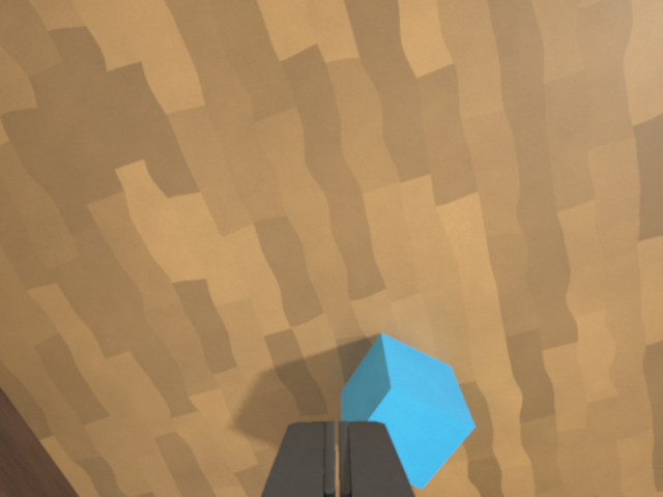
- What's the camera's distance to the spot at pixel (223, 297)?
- It's roughly 232 mm from the lens.
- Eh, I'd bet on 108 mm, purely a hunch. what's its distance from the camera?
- 232 mm.
